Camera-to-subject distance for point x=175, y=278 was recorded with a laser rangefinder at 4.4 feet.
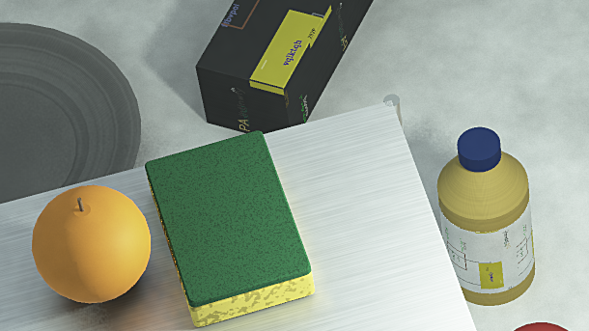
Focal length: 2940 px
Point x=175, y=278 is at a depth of 4.4 feet.
